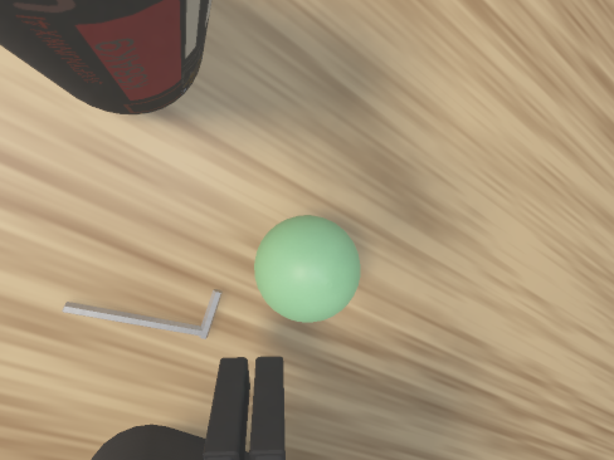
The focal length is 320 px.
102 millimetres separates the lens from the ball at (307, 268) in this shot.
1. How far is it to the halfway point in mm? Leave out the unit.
51
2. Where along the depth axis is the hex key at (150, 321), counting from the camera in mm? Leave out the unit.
119
